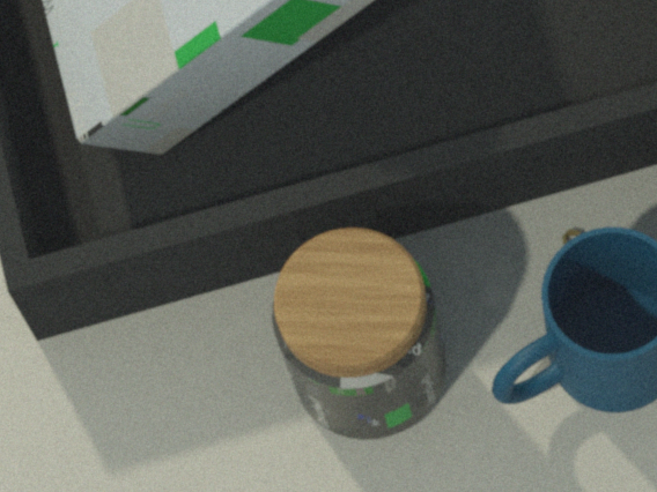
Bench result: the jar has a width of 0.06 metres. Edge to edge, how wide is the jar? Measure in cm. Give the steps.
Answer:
Physical size ~ 6.0 cm (from the question)
Answer: 6.0 cm
